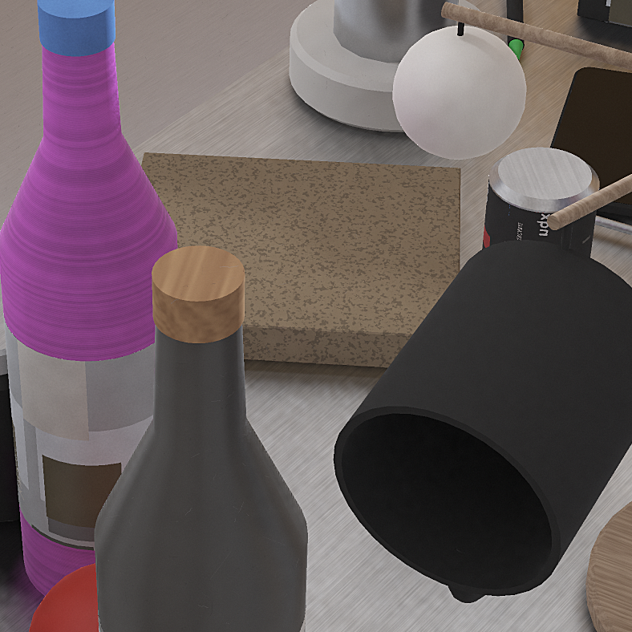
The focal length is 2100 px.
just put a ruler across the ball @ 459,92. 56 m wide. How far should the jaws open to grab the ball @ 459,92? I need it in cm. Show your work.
56 m can't be right, so I'll go by the picture.
Depth ≈ 88.5 cm
Endpoints: (400, 63), (518, 122)
Span in the image = √((518 − 400)² + (122 − 63)²) = 132 px
Real span = depth × span in the image / focal length = 88.5 × 132 / 2100 = 5.6 cm
